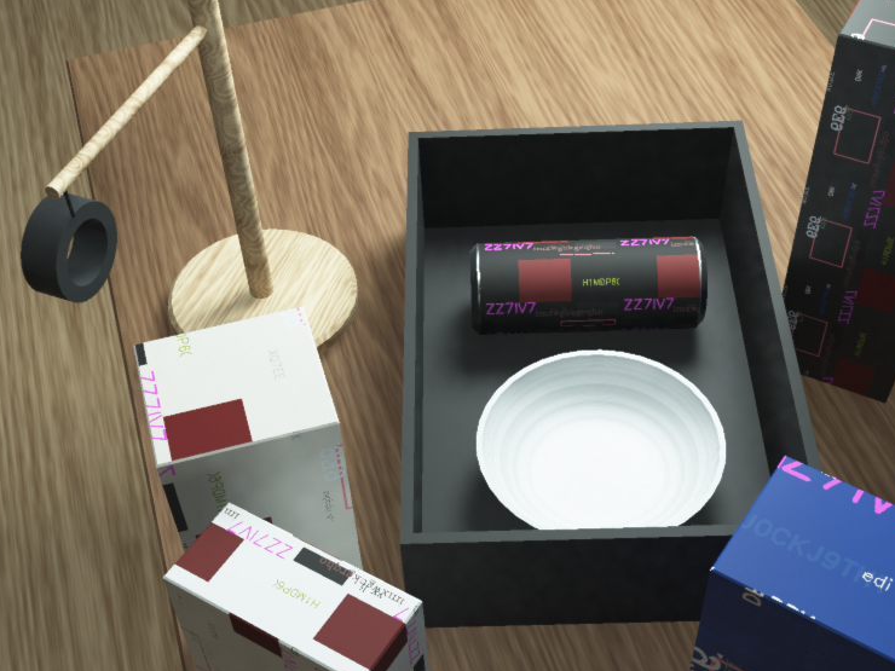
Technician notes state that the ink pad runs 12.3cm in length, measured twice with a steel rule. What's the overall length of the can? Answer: About 13.3cm.
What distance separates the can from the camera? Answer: About 75.9cm.
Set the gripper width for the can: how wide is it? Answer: About 5.1cm.
